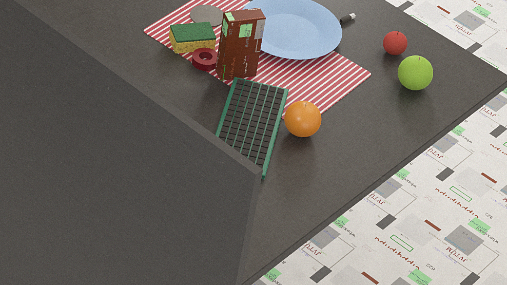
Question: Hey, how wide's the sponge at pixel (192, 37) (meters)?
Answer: 0.07

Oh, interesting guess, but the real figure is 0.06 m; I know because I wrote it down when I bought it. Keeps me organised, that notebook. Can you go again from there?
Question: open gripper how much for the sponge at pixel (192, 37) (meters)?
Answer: 0.06

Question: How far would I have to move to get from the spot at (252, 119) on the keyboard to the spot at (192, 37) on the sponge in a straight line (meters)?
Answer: 0.25

